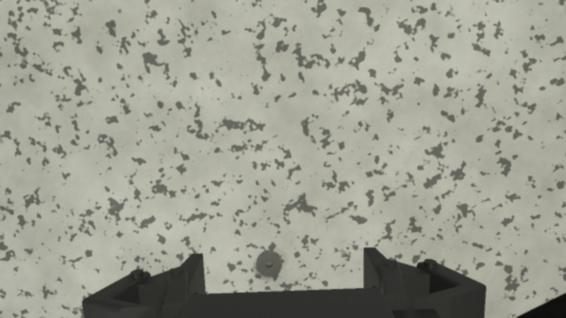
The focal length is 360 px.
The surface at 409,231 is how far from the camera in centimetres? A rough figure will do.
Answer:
37 cm
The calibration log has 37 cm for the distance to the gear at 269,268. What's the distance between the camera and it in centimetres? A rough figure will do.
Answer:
37 cm
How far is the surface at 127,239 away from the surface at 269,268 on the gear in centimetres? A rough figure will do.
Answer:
15 cm
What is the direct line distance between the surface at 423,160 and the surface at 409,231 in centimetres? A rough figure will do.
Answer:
8 cm
